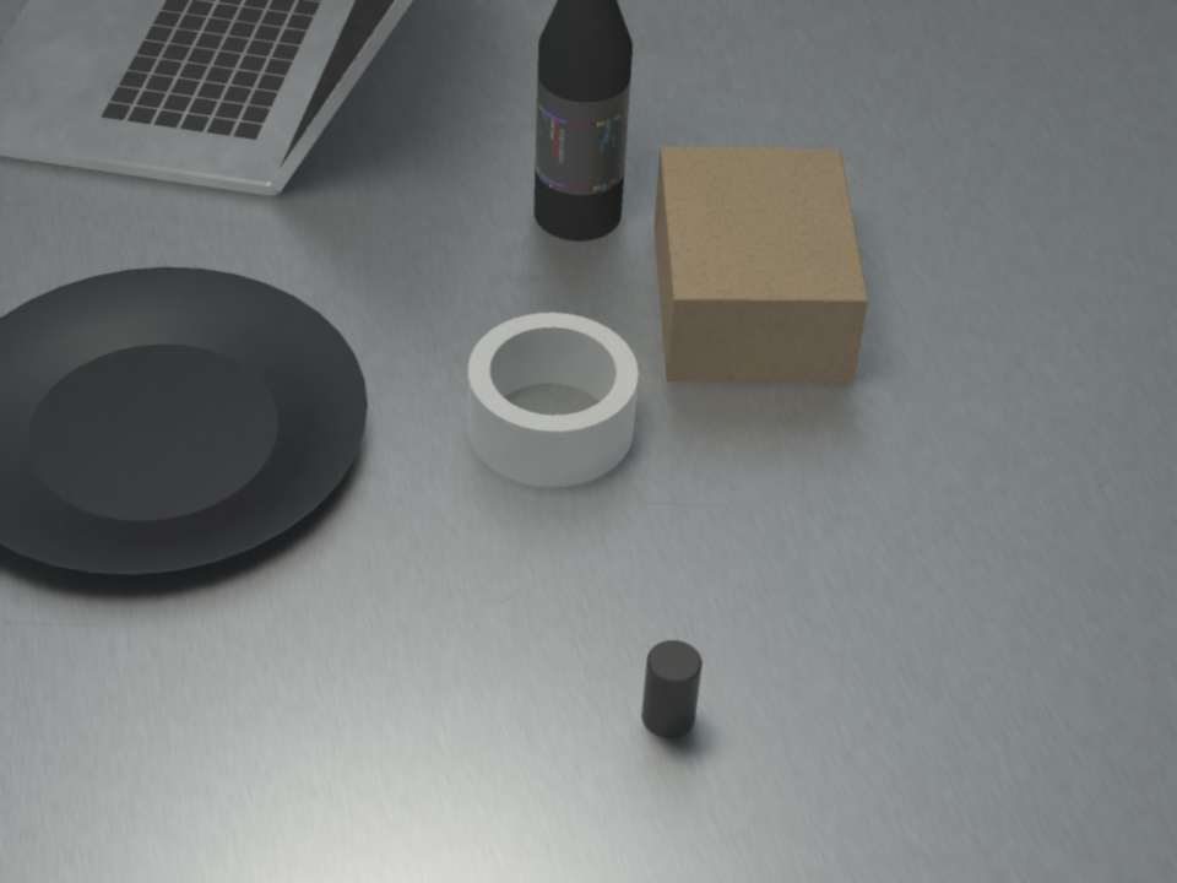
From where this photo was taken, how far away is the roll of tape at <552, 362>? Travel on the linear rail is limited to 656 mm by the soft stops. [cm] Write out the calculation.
Actual size ≈ 9.8 cm
Edges: (468, 399), (635, 399)
Size in the image = 635 - 468 = 167 px
Focal length ≈ 2130 px
Distance = focal length * actual size / size in the image = 2130 * 9.8 / 167 = 125.0 cm
